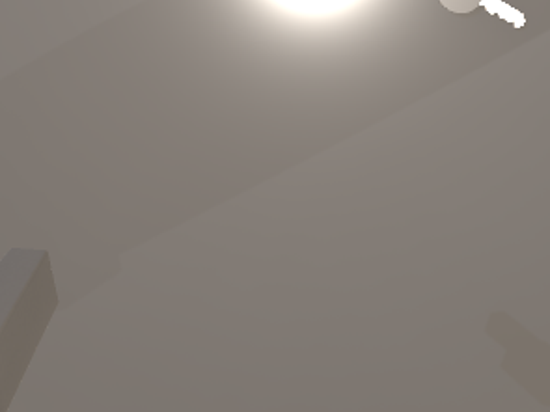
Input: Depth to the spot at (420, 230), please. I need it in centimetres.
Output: About 30.1 centimetres from the camera.
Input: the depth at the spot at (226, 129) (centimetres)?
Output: Looks like 27.3 centimetres.
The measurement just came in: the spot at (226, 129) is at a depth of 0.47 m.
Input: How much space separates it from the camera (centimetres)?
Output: According to the information above, 47 centimetres.
